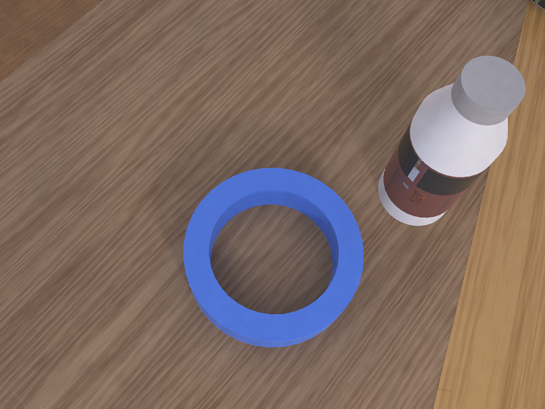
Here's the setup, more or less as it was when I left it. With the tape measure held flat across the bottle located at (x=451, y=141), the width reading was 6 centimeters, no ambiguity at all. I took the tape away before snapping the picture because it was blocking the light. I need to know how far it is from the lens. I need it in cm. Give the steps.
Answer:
Real size = 6.0 cm (given)
Endpoints: (418, 109), (484, 170)
Size in the image = √((484 − 418)² + (170 − 109)²) = 90 px
Focal length ≈ 570 px
Distance = focal length × real size ÷ size in the image = 570 × 6.0 ÷ 90 = 38.0 cm
